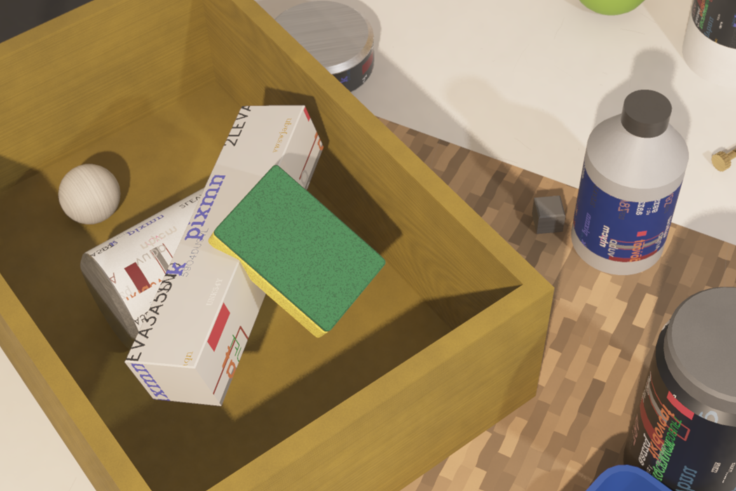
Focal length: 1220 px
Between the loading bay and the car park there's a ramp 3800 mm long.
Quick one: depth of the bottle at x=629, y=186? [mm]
Around 772 mm.
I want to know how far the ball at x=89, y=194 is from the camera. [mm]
That's 847 mm.
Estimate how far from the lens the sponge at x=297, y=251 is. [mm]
That's 706 mm.
